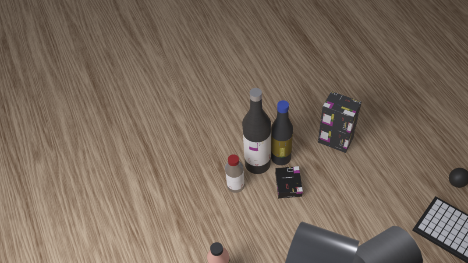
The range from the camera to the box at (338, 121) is 143 cm.
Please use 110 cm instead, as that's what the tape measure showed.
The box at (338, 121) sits 110 cm from the camera.
